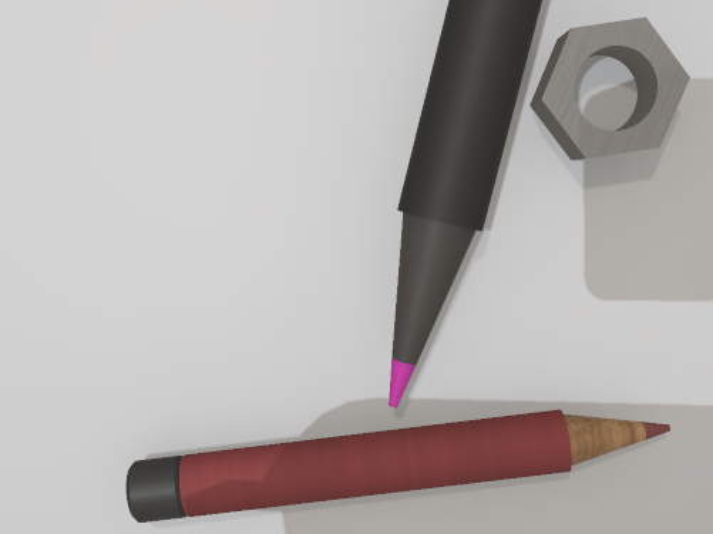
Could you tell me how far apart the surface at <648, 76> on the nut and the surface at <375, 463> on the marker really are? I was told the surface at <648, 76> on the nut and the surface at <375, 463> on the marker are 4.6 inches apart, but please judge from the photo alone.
3.8 inches
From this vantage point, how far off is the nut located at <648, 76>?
7.2 inches
